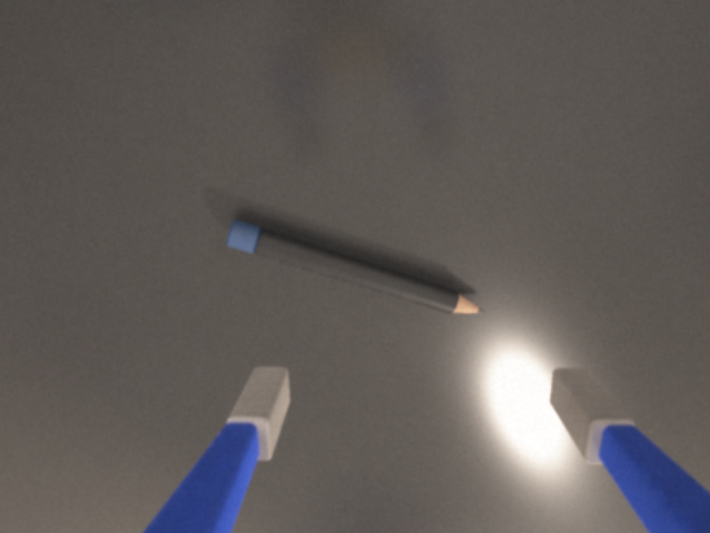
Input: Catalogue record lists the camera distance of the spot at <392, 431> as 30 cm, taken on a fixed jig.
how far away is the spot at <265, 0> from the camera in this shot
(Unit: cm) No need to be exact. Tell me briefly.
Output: The camera is 16 cm from the spot at <265, 0>.
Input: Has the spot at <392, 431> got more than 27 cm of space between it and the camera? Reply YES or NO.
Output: YES
